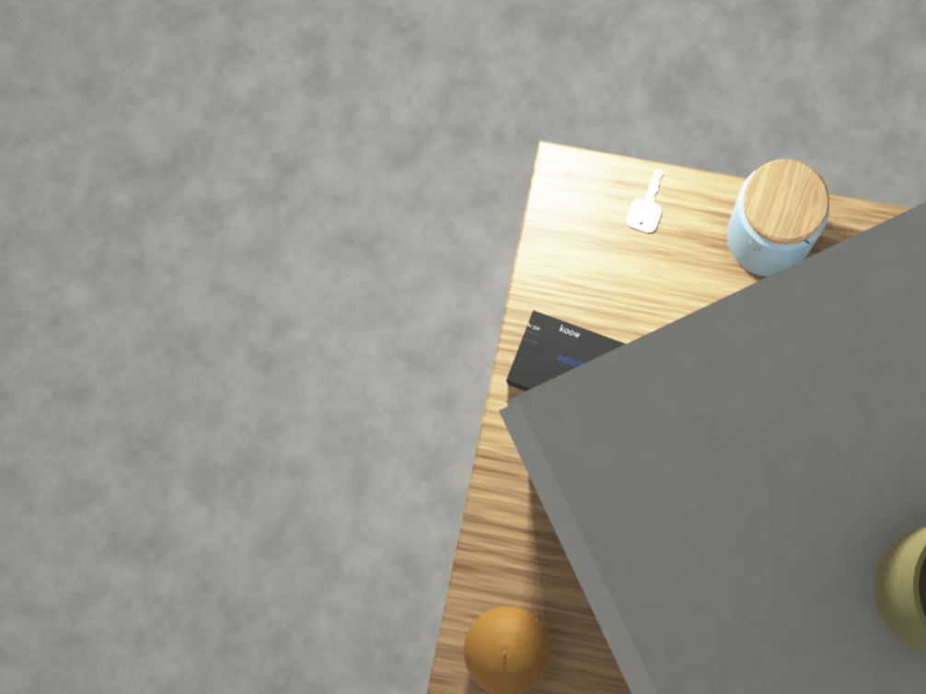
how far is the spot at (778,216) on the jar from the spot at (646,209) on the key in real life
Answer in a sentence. The distance from the spot at (646,209) on the key to the spot at (778,216) on the jar is 16.8 cm.
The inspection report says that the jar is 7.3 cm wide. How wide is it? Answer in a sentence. The physical width of the jar comes out to 7.3 cm.
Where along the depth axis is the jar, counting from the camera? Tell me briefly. The jar is at a depth of 120.5 cm.
